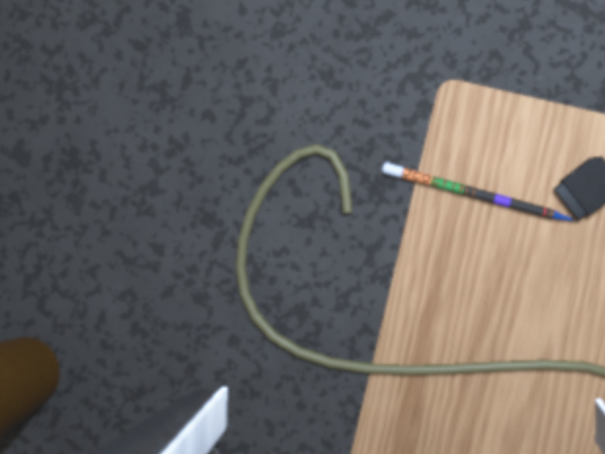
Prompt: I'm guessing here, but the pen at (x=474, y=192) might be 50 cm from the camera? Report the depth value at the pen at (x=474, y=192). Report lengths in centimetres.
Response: 37.9 cm

